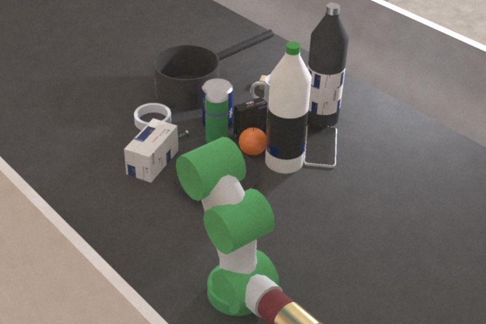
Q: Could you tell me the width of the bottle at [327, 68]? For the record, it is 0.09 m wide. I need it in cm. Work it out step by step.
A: Physical span ≈ 9.0 cm (given)
No estimate is needed, so the answer is 9.0 cm.
